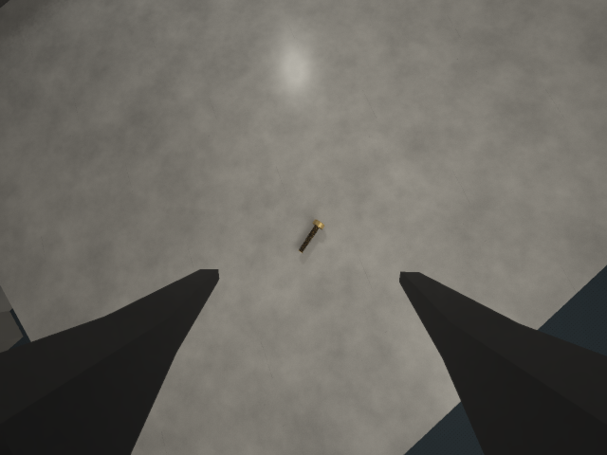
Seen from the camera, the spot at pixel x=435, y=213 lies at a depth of 30 cm.
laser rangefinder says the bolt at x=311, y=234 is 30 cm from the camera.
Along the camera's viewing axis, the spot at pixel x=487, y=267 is 28.3 cm out.
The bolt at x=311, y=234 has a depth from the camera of 30 cm.
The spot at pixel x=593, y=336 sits 100.8 cm from the camera.
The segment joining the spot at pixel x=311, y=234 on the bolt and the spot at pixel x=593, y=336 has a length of 146.7 cm.
